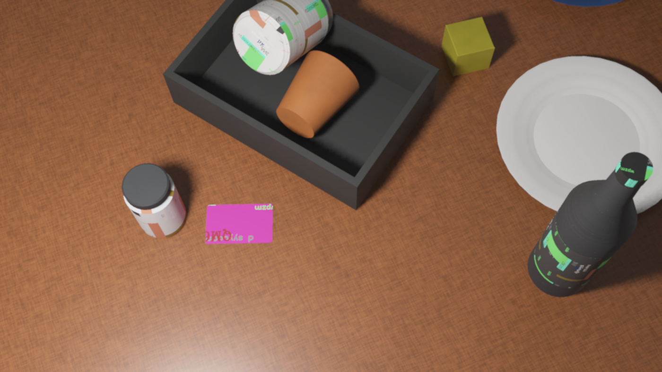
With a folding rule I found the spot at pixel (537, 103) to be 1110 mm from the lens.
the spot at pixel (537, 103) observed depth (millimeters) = 1110
